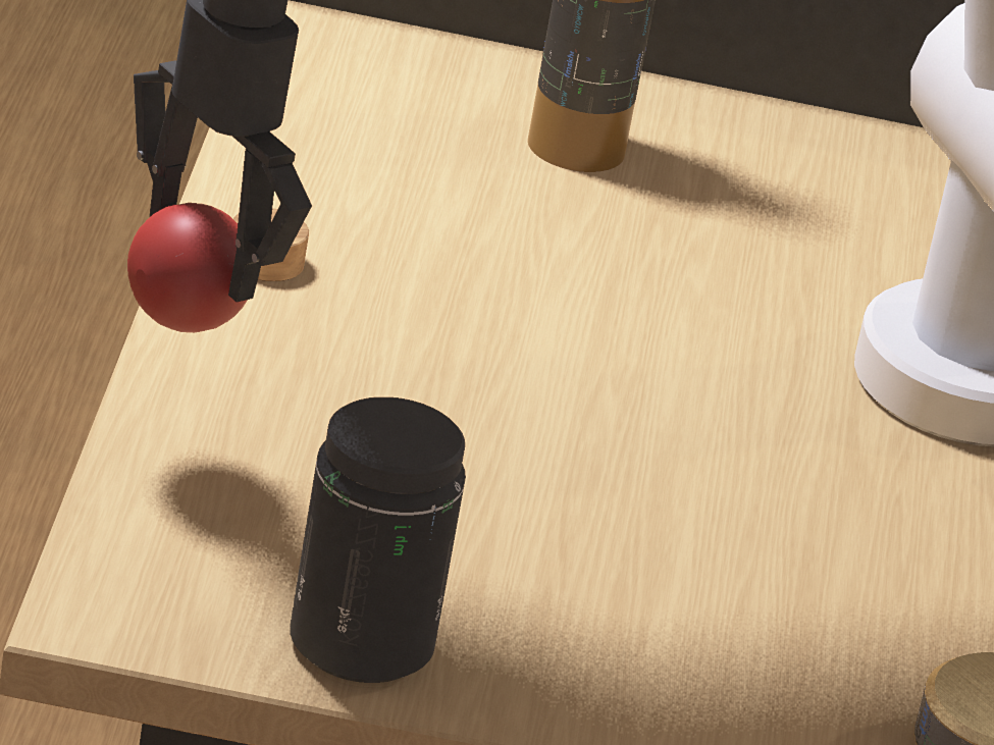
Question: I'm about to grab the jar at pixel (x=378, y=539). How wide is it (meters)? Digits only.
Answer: 0.07

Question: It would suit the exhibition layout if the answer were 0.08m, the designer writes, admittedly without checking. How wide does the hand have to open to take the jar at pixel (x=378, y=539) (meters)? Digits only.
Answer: 0.07

